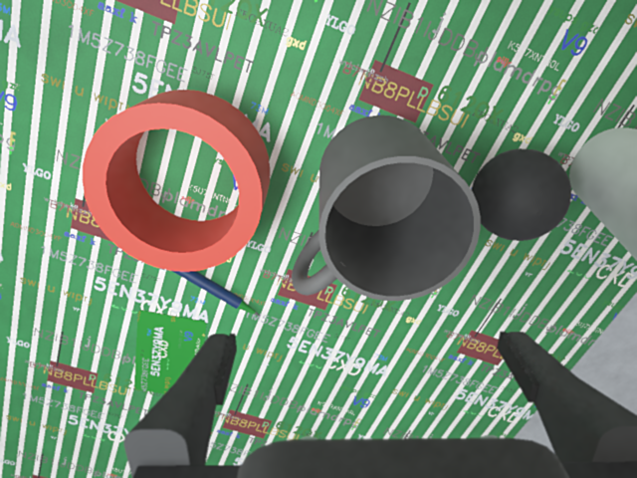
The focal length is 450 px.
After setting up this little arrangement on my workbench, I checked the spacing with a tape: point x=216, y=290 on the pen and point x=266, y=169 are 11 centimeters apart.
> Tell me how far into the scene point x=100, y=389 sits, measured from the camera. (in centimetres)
40.5
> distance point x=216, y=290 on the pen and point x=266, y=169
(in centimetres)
11
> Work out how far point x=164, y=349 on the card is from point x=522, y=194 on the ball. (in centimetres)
30.3
